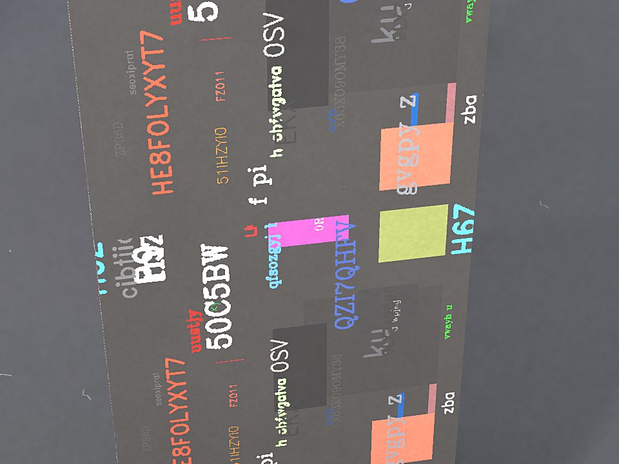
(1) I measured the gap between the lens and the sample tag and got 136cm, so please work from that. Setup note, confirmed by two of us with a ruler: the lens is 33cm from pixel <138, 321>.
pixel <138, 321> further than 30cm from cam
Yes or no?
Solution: Yes
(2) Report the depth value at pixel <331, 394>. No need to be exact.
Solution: ~35cm
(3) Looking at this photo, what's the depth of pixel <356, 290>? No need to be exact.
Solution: ~34cm
